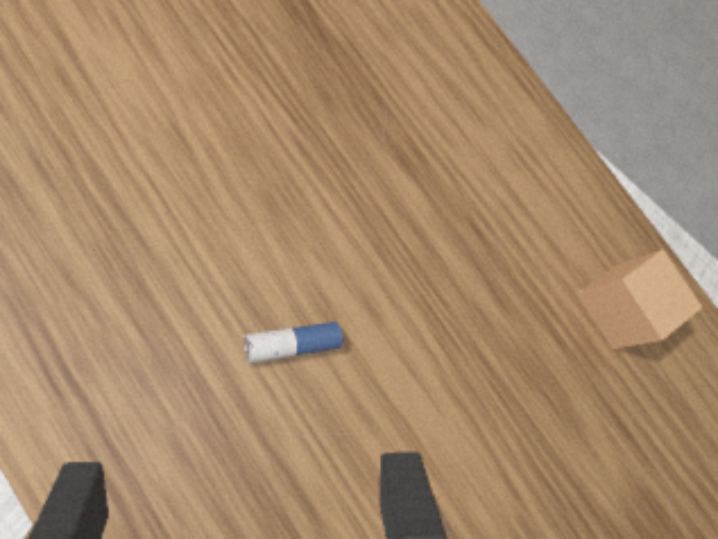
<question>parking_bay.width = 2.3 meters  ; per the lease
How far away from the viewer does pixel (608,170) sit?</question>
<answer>About 0.463 meters</answer>
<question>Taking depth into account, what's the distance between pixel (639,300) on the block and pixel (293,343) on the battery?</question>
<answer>About 0.2 meters</answer>
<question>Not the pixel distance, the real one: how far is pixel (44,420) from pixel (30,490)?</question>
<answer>About 0.03 meters</answer>
